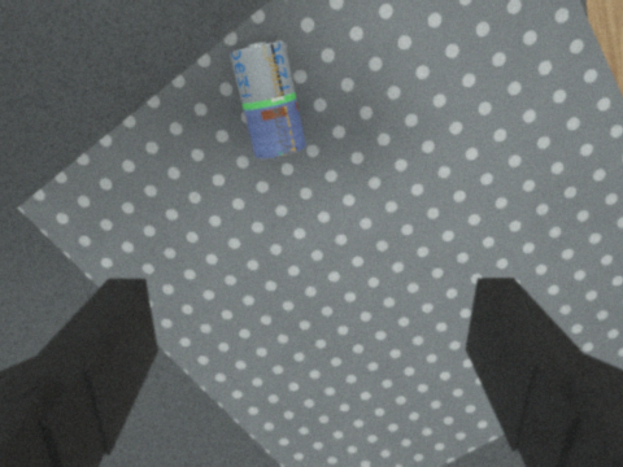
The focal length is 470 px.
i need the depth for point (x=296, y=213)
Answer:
10.4 inches
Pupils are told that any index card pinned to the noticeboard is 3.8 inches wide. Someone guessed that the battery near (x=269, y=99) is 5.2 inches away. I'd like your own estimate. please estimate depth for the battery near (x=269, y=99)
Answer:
8.5 inches
